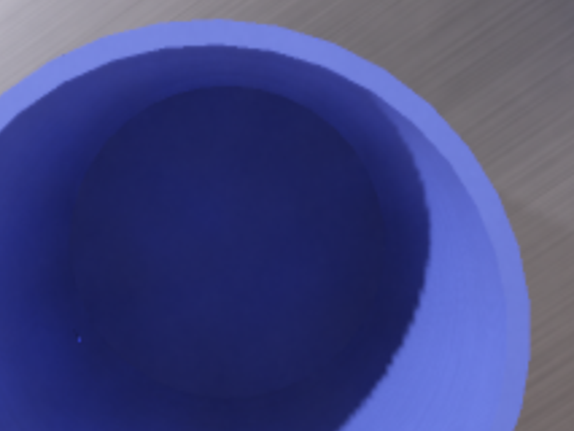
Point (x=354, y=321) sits 23 cm from the camera.
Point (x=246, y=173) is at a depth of 23 cm.
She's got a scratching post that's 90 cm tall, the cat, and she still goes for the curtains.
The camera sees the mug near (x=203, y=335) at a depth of 23 cm.
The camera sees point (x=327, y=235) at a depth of 23 cm.
